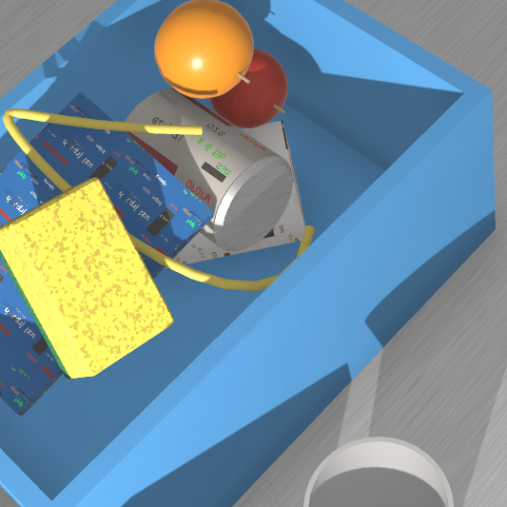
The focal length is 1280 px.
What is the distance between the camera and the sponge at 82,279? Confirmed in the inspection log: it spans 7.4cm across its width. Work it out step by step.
True size = 7.4 cm, as given
Opposite edges: (29, 310), (137, 251)
Apparent size = sqrt((137 - 29)^2 + (310 - 251)^2) = 123 px
Depth = focal length * true size / apparent size = 1280 * 7.4 / 123 = 77.0 cm
